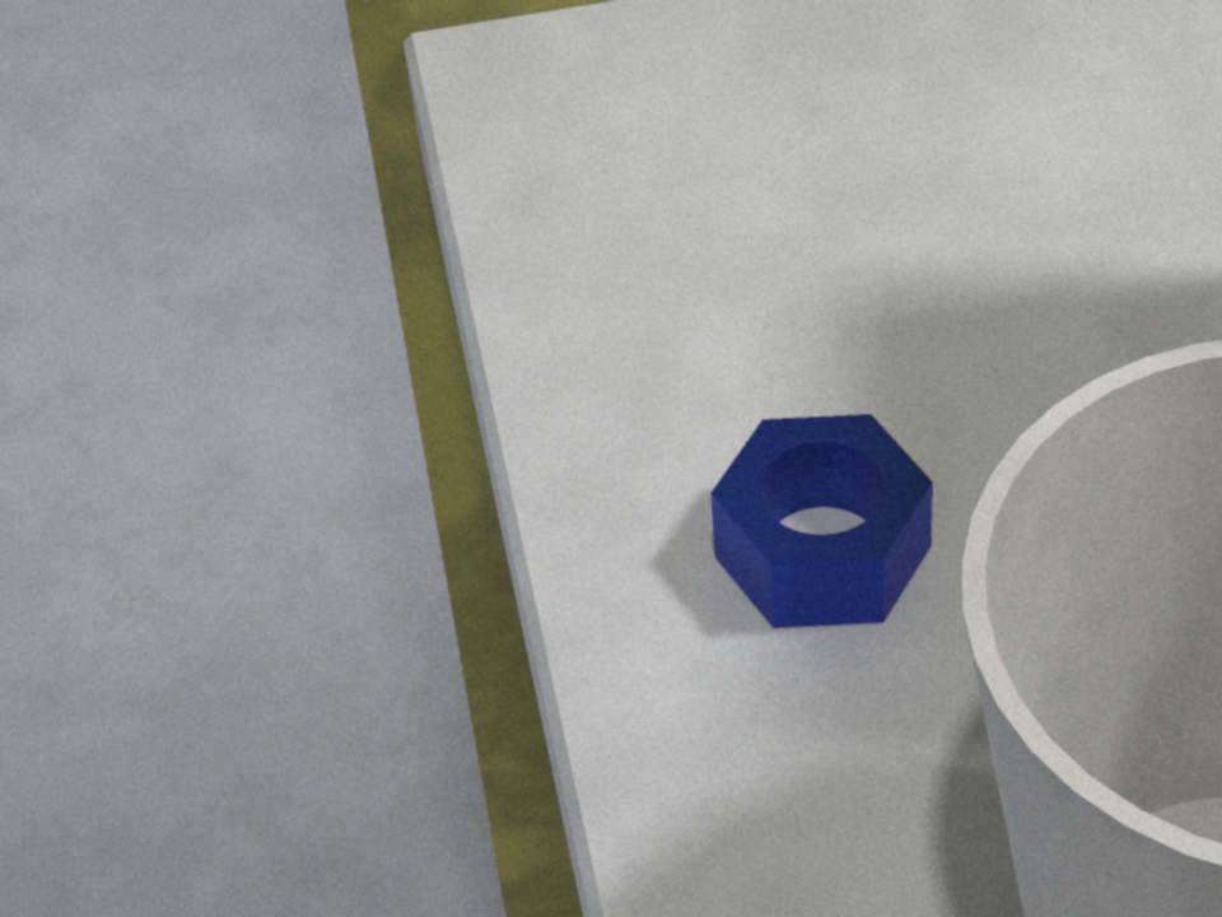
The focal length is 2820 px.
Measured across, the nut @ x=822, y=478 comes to 36 millimeters.
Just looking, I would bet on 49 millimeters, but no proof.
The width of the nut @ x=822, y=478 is 36 millimeters.
